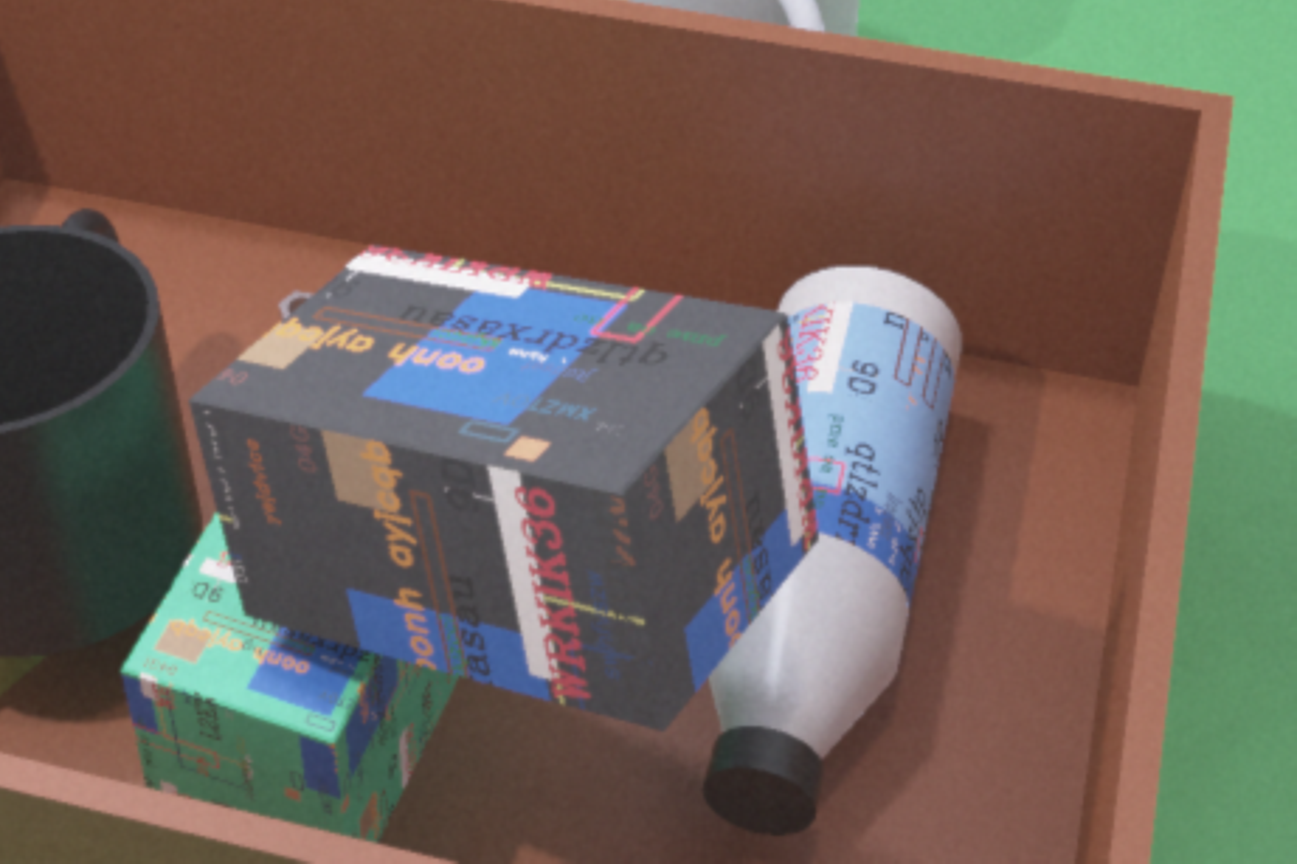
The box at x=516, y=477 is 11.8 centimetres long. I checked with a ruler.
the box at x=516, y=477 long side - 11.8 centimetres.
